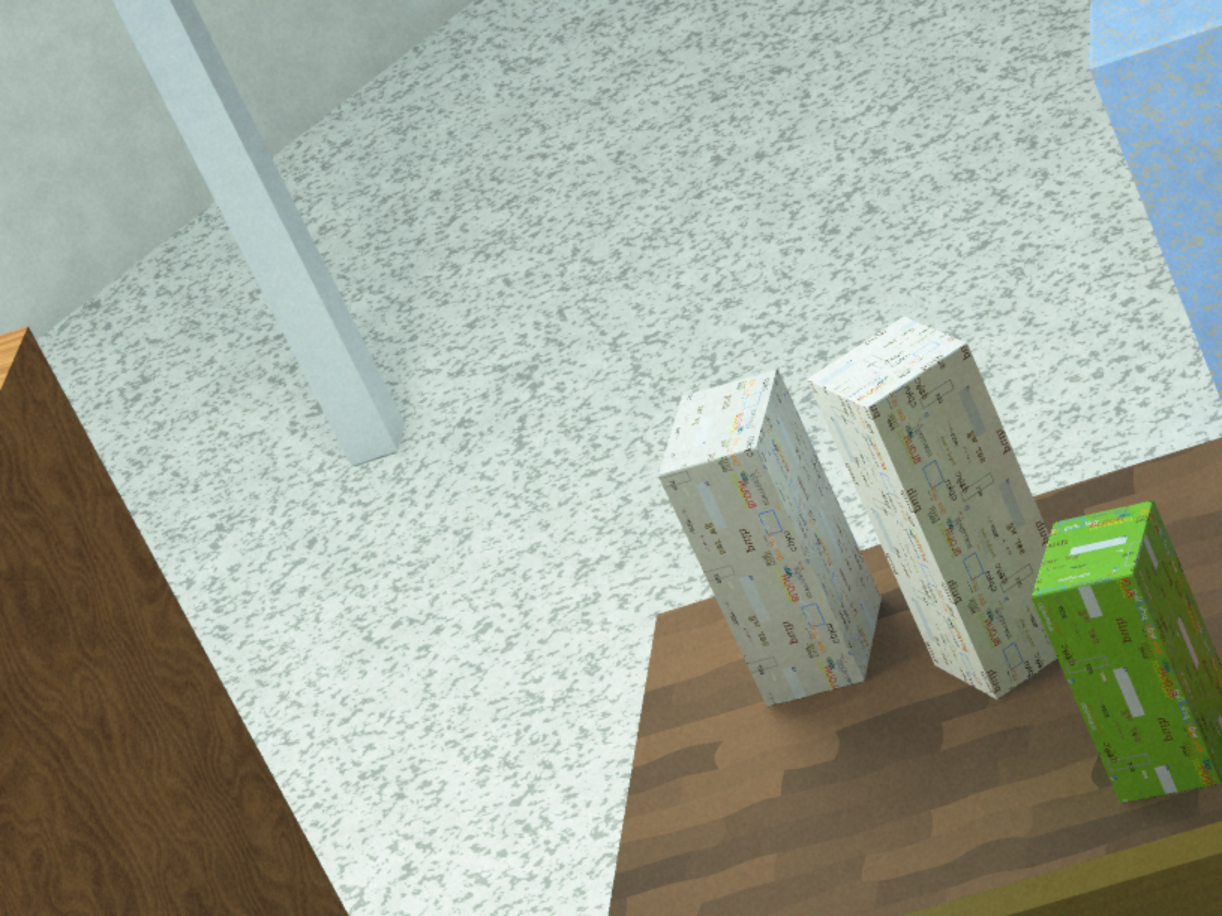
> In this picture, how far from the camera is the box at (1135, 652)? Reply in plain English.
The z-distance from the camera to the box at (1135, 652) is 2.34 m.
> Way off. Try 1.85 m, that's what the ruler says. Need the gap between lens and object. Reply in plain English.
The camera depth at the box at (1135, 652) is 1.85 m.
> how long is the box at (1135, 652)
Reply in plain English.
Along its longest axis, the box at (1135, 652) measures 0.12 m.
